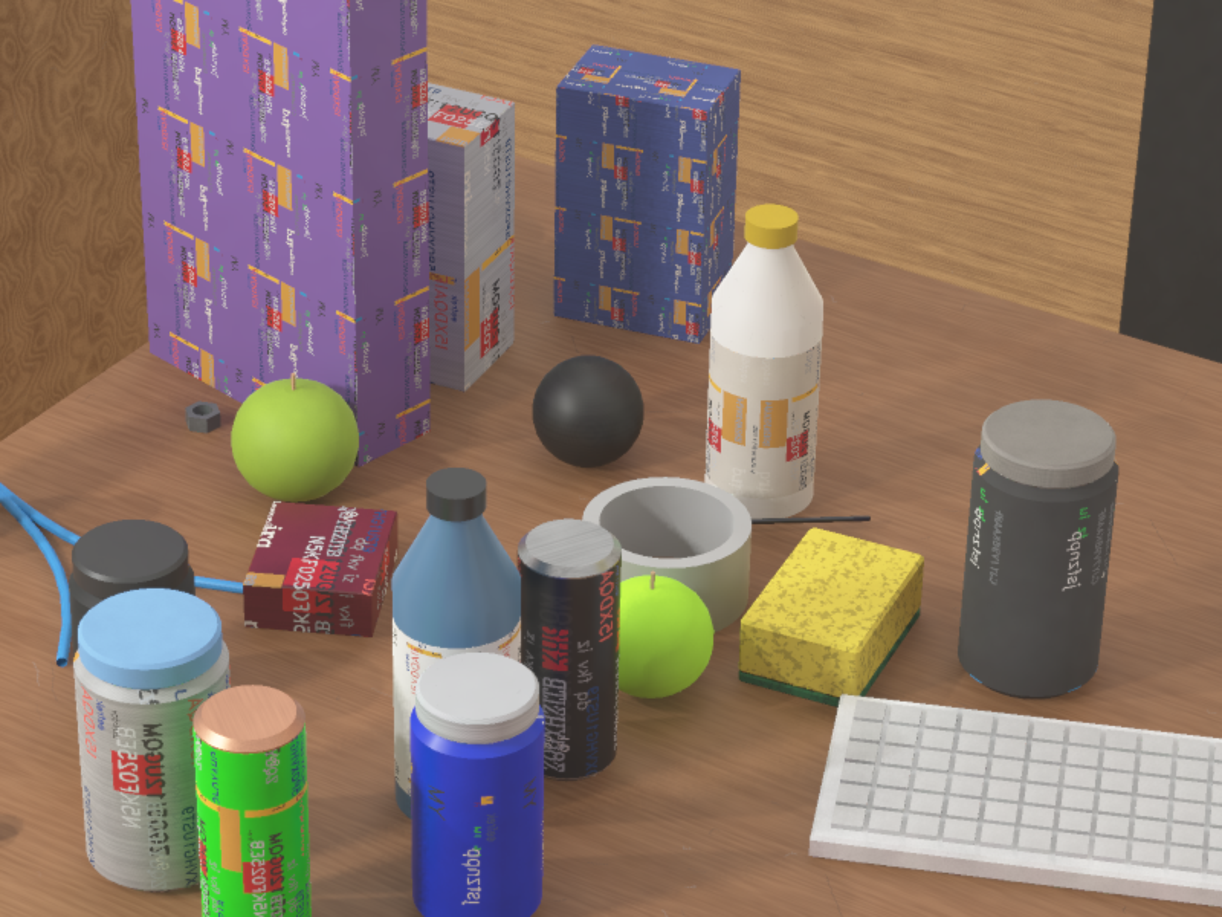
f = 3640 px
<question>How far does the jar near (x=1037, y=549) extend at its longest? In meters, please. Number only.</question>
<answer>0.16</answer>
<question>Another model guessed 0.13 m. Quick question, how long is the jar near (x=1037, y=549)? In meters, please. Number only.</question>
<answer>0.16</answer>
